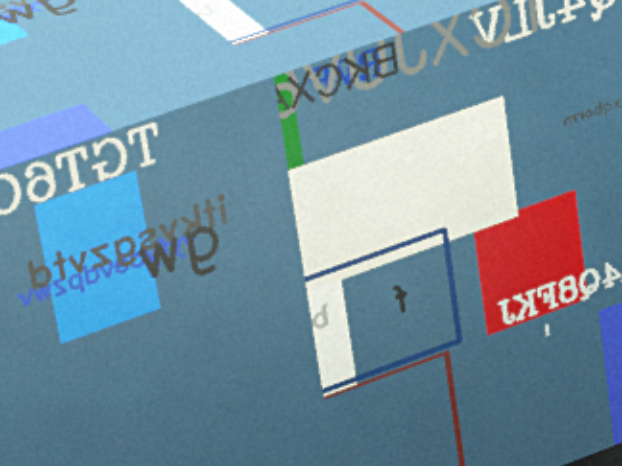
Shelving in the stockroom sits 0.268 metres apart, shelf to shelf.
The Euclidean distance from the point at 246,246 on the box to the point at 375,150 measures 0.028 metres.
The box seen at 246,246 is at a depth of 0.667 metres.
